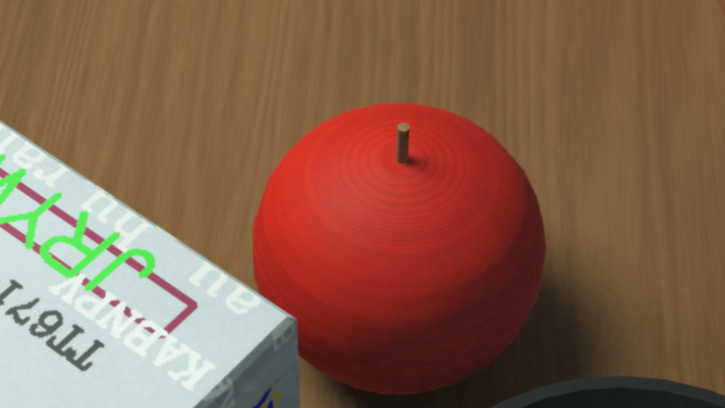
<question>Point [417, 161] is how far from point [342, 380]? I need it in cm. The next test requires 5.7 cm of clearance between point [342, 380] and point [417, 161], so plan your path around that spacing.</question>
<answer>about 5.3 cm</answer>
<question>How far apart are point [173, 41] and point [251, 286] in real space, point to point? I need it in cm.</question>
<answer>about 8.7 cm</answer>
